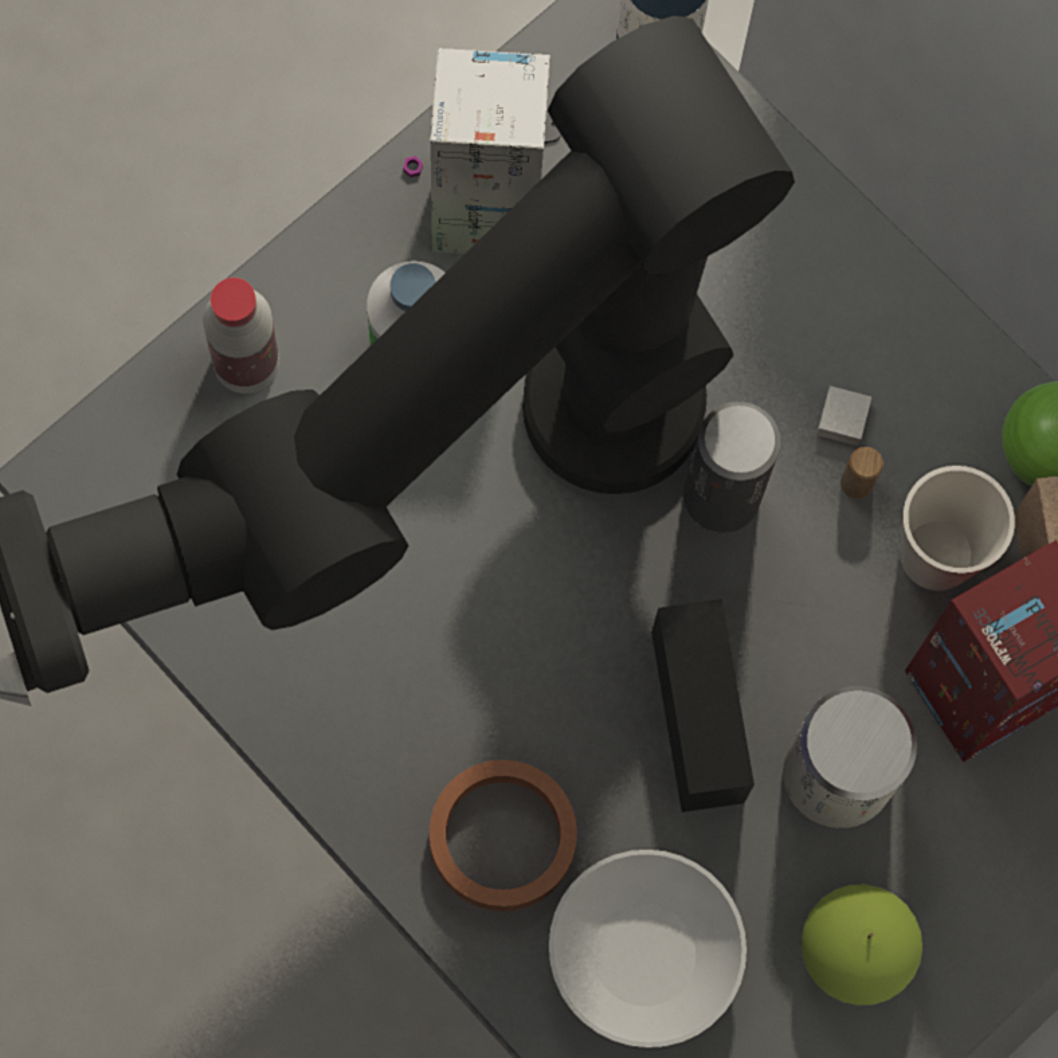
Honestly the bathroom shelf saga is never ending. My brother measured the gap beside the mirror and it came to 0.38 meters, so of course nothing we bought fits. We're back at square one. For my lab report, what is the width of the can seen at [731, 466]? 0.05 meters
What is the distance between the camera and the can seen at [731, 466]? 1.88 meters
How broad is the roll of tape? 0.1 meters
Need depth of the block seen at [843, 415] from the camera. 2.02 meters
